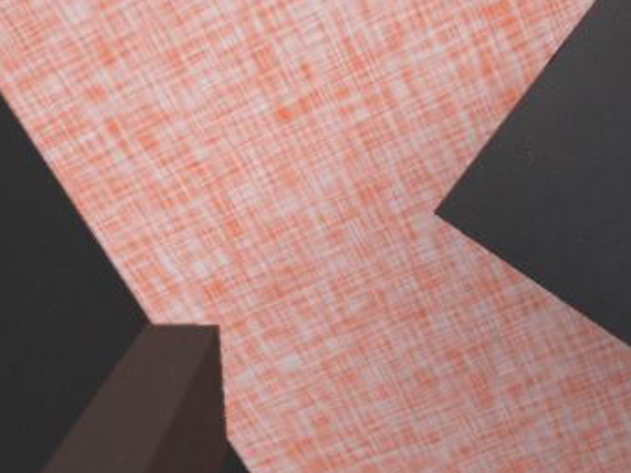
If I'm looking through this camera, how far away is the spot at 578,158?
0.258 metres
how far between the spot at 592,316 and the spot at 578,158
0.061 metres
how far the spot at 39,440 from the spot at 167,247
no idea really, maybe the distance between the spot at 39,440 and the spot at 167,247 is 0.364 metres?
1.054 metres
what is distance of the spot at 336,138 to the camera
0.267 metres
